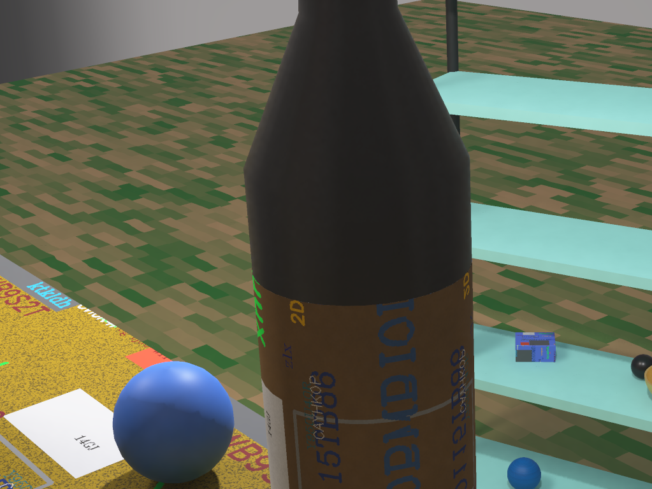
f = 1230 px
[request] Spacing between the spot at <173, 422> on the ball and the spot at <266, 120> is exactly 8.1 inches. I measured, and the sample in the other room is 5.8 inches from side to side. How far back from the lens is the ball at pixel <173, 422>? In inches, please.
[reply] The depth of the ball at pixel <173, 422> is 22.4 inches.
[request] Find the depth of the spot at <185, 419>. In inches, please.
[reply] The camera sees the spot at <185, 419> at a depth of 22.4 inches.
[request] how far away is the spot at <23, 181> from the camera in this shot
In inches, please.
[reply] Relative to the camera, the spot at <23, 181> sits at a depth of 161.9 inches.
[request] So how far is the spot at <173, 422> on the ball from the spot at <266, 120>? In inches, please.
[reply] A straight line from the spot at <173, 422> on the ball to the spot at <266, 120> would be 8.1 inches long.
